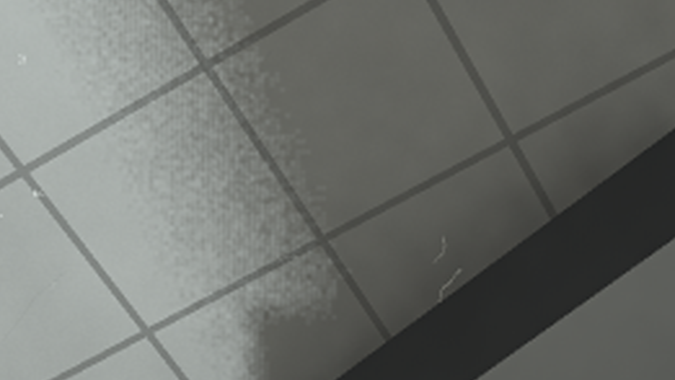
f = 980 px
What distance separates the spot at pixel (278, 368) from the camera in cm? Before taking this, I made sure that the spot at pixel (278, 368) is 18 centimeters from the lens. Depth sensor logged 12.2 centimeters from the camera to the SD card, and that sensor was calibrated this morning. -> 18 centimeters.
